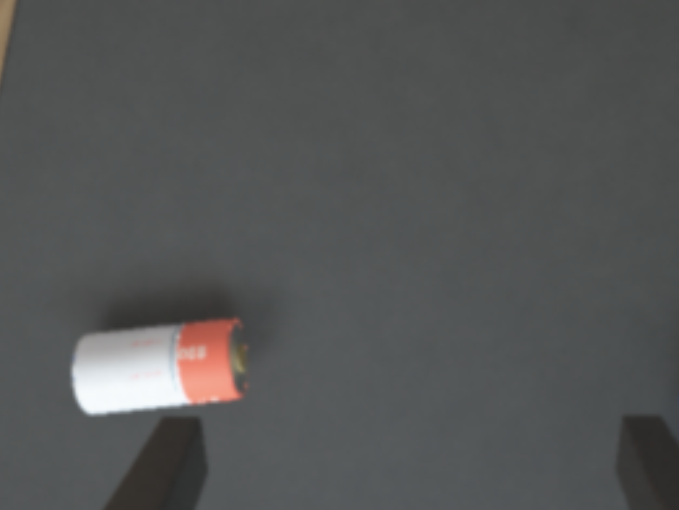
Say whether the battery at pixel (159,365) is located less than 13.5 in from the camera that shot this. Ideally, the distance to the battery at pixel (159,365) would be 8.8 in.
Yep
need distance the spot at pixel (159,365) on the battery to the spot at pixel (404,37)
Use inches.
5
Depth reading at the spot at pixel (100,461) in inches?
12.1
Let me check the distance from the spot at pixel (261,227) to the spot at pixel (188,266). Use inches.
1.1
